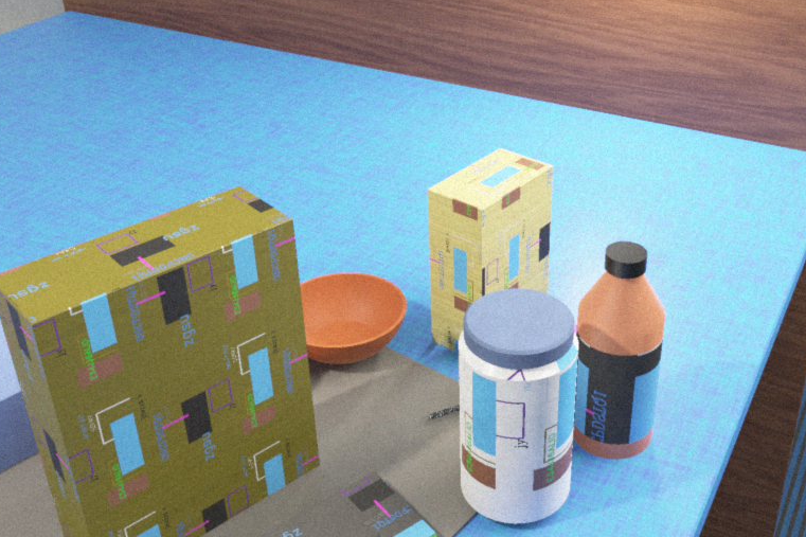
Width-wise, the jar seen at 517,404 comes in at 7.6 cm.
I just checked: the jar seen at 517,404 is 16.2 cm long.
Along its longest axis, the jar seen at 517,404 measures 16.2 cm.
